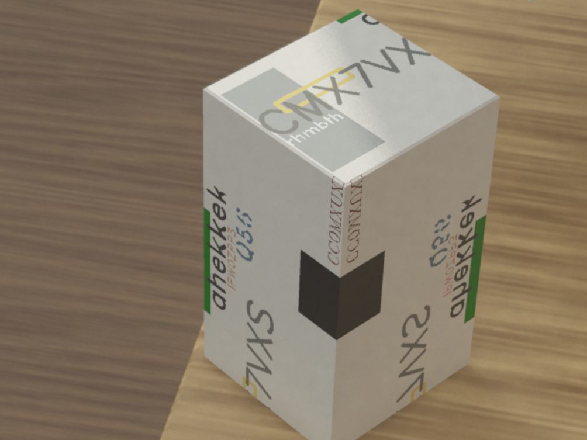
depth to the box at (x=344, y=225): 632mm
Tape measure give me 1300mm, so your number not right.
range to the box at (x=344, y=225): 1300mm
